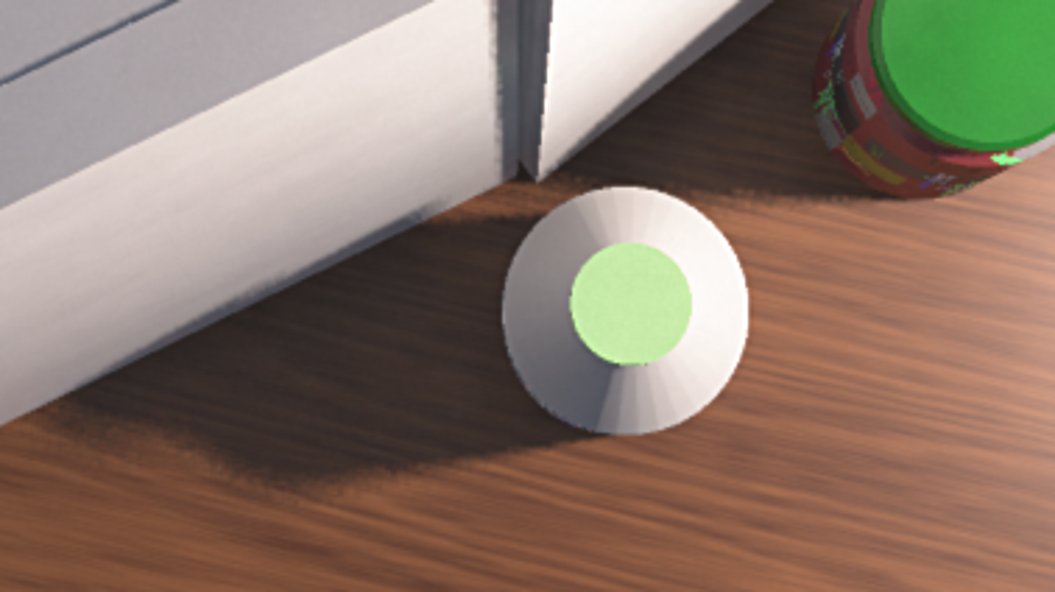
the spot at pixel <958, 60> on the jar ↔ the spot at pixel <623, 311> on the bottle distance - 10.4 centimeters
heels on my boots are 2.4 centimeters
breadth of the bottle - 6.3 centimeters
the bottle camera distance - 83.4 centimeters
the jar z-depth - 84.3 centimeters
